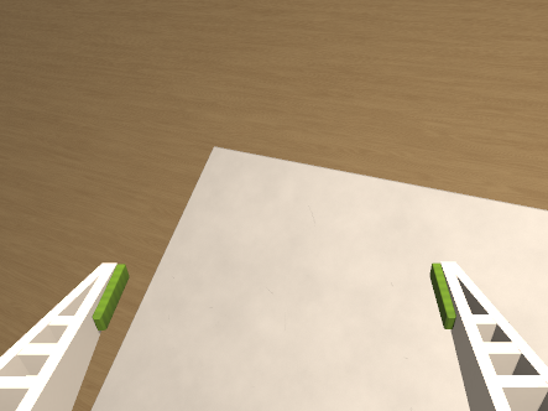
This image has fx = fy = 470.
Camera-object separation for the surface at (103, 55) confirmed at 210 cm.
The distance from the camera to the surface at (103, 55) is 210 cm.
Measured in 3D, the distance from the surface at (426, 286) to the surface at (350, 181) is 12.9 cm.
